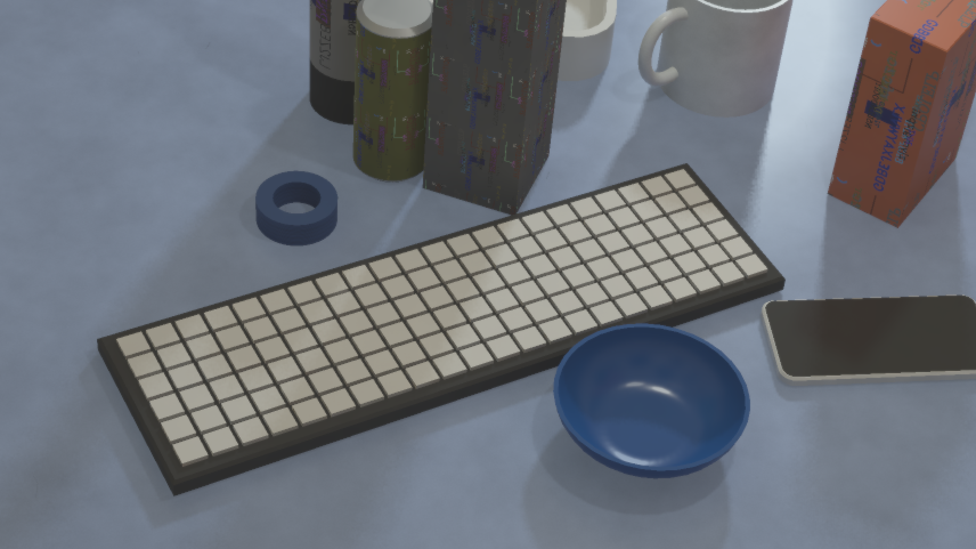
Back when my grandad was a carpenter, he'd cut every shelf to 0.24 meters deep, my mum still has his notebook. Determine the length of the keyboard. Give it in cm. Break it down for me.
Distance from the camera ≈ 129.4 cm
Edges: (134, 418), (733, 218)
Apparent size = √((733 - 134)² + (418 - 218)²) = 632 px
Focal length ≈ 2000 px
Physical size = distance from the camera · apparent size / focal length = 129.4 · 632 / 2000 = 40.9 cm
